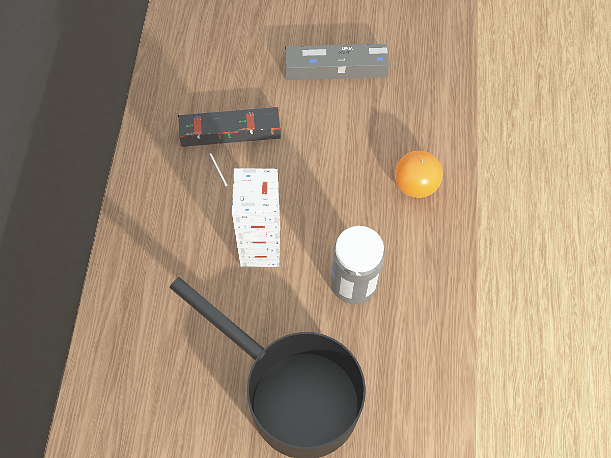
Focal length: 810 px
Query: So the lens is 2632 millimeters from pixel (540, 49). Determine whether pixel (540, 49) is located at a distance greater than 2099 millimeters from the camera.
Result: Yep
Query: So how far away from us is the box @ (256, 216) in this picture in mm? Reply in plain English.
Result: The depth is 1287 millimeters.
